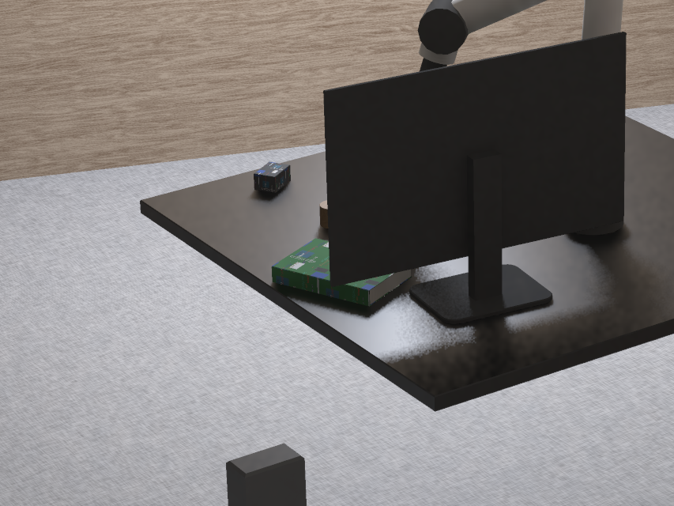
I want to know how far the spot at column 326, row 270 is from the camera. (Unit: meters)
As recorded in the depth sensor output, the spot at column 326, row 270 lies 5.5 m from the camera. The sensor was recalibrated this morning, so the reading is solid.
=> 5.5
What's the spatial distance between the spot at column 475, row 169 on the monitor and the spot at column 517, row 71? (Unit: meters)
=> 0.21
